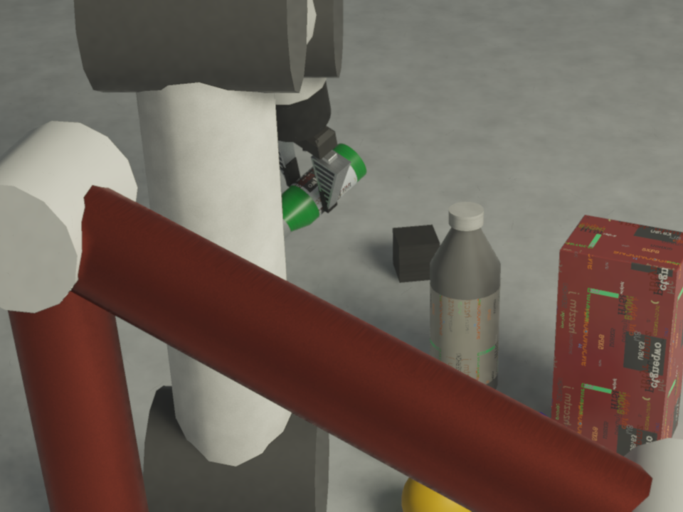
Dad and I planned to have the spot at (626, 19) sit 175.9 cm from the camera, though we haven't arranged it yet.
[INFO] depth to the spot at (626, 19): 216.2 cm.
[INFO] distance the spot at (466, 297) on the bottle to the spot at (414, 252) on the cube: 23.7 cm.
